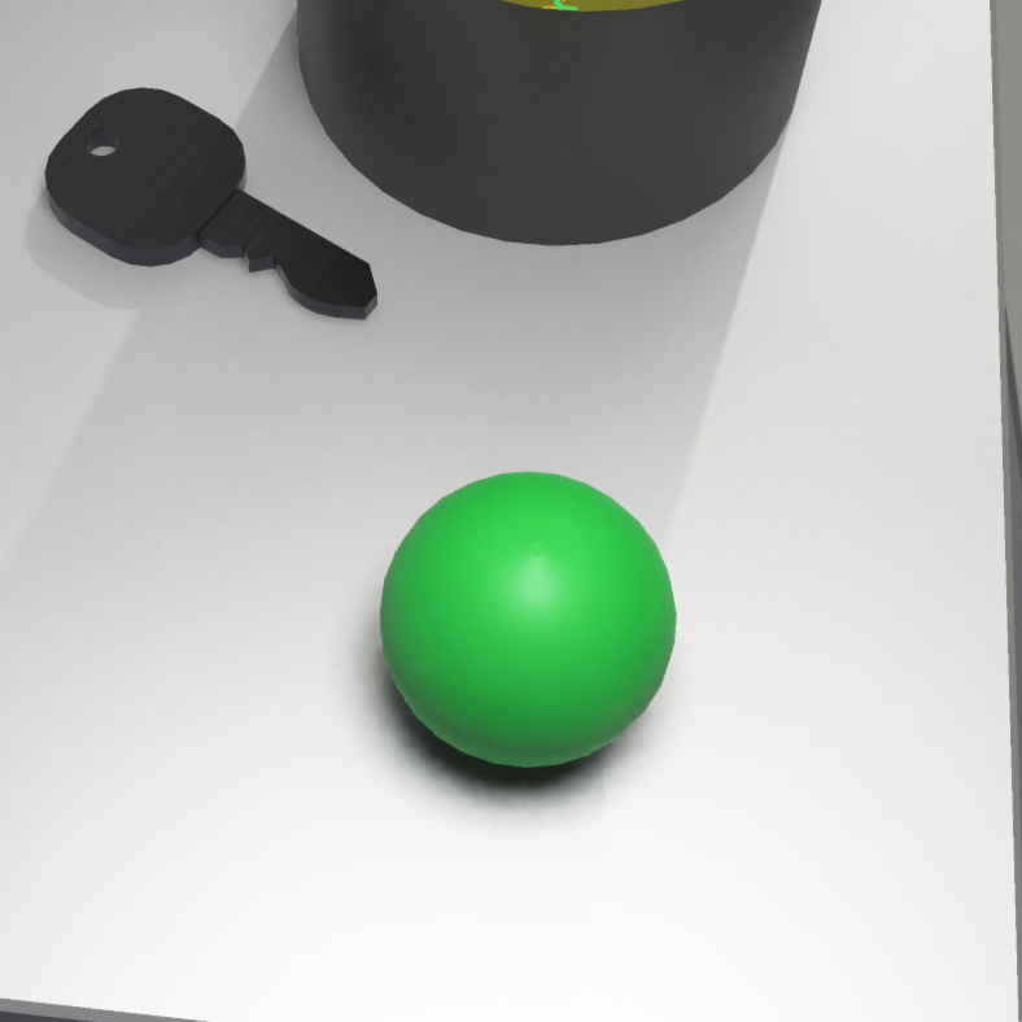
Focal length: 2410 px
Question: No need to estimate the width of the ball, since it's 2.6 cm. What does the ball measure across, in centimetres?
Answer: The span of the ball from edge to edge is 2.6 cm.

